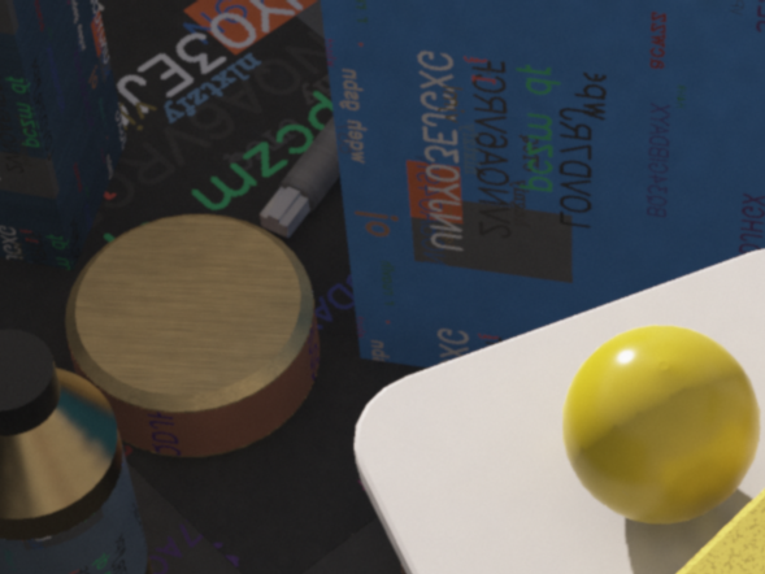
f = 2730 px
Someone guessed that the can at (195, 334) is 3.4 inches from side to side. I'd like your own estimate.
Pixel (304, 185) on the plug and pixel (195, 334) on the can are 3.6 inches apart.
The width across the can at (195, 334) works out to 3.3 inches.
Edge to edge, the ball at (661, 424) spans 1.6 inches.
